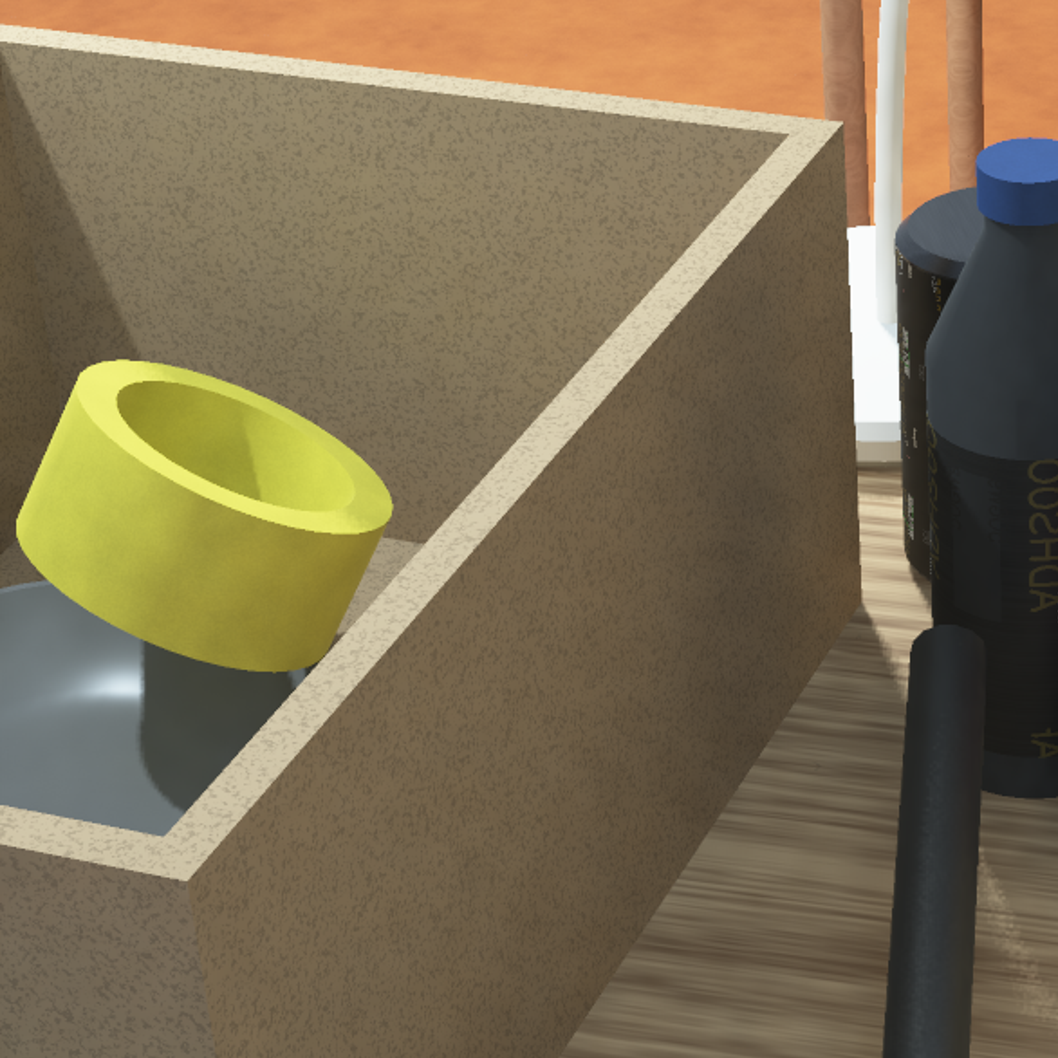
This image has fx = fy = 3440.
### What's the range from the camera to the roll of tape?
982 millimetres

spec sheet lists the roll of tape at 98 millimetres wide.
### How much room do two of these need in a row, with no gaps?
196 millimetres

